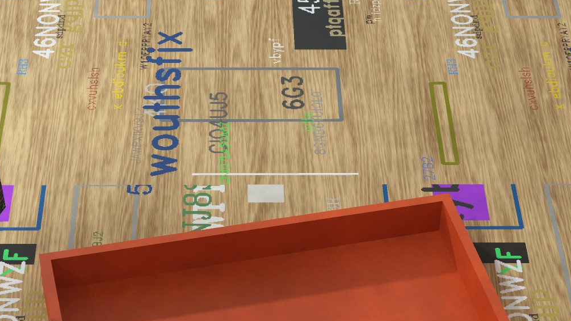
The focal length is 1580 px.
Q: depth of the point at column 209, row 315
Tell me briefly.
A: 45.3 inches.
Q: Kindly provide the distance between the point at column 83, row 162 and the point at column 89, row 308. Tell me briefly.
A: 6.6 inches or so.
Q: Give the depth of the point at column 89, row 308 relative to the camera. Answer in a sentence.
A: It's 45.4 inches away.
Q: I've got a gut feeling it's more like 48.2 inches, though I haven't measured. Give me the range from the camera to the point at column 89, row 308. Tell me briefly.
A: Close to 45.4 inches.
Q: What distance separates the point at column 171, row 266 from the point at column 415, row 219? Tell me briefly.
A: Approximately 7.5 inches.
